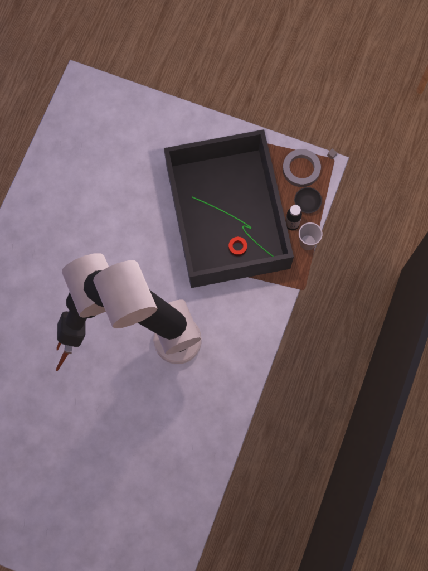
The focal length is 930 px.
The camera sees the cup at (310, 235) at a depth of 278 cm.
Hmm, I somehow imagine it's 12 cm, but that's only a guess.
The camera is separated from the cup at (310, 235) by 278 cm.
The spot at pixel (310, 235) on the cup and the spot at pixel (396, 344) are 44 cm apart.
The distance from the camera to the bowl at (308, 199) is 281 cm.
